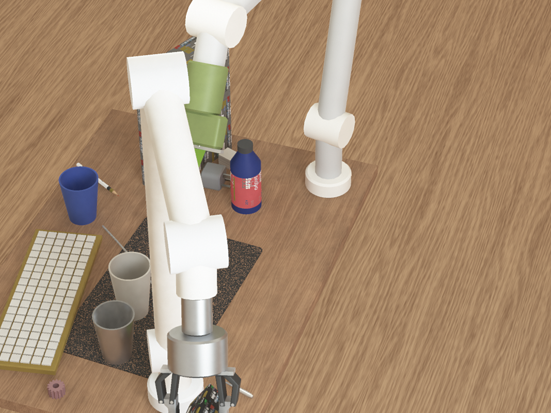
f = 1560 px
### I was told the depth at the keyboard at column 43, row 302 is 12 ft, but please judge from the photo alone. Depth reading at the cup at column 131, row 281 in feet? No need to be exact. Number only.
9

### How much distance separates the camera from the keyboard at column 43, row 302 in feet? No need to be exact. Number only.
9

